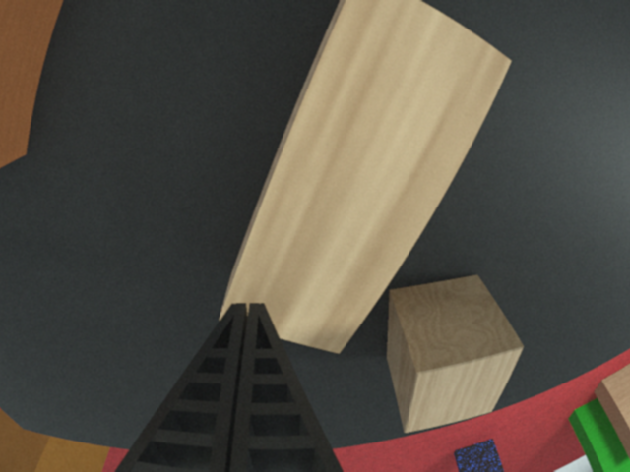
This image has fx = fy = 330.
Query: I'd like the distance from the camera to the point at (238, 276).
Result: Approximately 90 mm.
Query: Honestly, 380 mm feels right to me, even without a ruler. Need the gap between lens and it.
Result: Approximately 90 mm.
